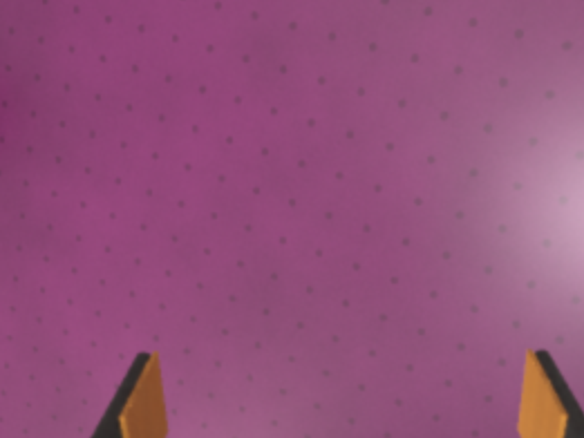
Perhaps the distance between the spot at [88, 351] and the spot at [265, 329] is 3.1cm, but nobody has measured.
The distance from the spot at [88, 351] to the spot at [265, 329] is 6.7cm.
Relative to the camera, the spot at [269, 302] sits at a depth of 19.6cm.
